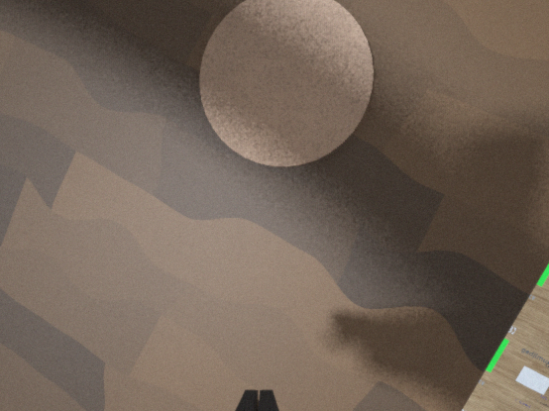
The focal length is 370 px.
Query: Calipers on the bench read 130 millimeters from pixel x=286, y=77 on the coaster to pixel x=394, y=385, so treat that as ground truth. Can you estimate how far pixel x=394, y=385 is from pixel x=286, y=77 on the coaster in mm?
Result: 130 millimeters
